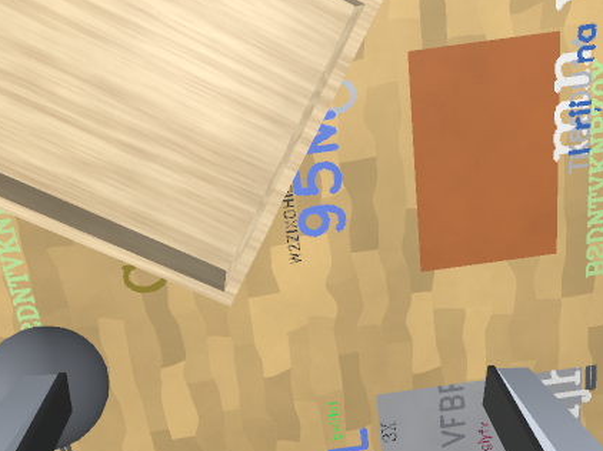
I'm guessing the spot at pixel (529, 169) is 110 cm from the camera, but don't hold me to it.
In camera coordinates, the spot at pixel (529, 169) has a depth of 37 cm.
